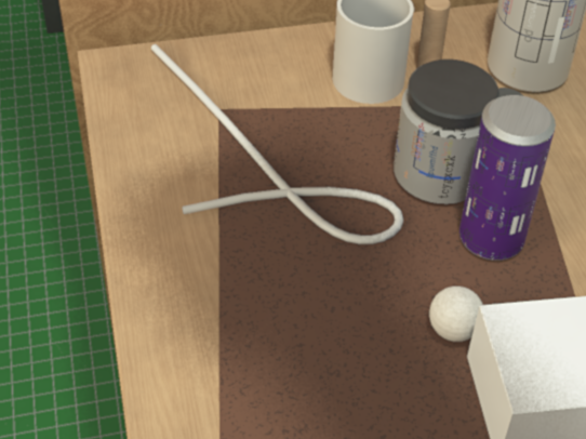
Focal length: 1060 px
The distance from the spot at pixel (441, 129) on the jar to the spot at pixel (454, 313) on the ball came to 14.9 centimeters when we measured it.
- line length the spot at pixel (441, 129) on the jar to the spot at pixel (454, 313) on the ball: 14.9 centimeters
